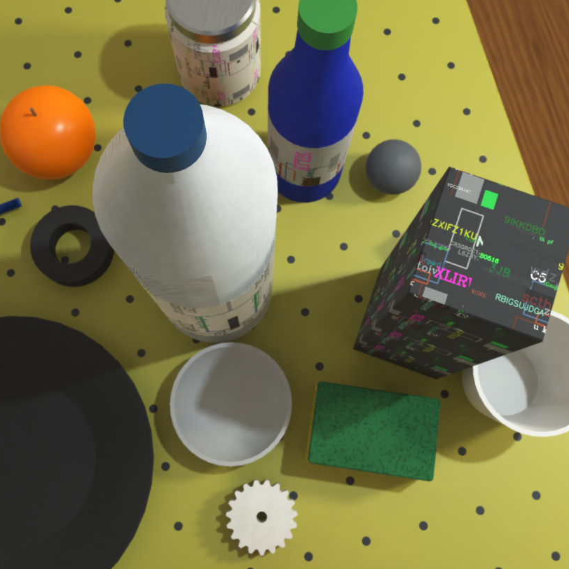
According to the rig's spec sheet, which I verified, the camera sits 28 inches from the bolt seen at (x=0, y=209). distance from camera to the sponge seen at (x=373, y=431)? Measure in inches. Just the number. 25.4
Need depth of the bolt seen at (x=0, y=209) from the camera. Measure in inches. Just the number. 28
